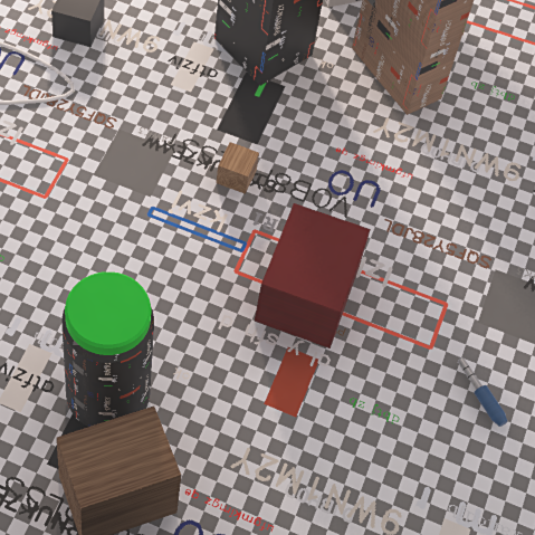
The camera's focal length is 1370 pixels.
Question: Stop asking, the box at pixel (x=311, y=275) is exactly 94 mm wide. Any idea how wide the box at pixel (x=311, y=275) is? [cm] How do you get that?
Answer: Real size ≈ 9.4 cm (your figure)
There's nothing to calculate: the width is 9.4 cm.
